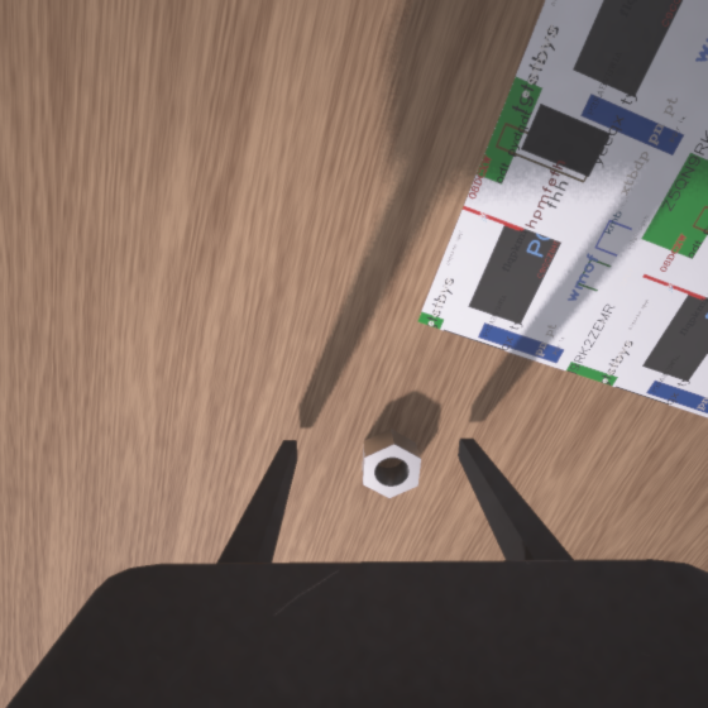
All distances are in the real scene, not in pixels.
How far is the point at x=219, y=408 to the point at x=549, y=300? ~6 in
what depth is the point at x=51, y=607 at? Around 8 in.
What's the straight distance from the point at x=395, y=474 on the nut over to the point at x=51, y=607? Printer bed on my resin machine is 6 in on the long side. It comes to 9 in.
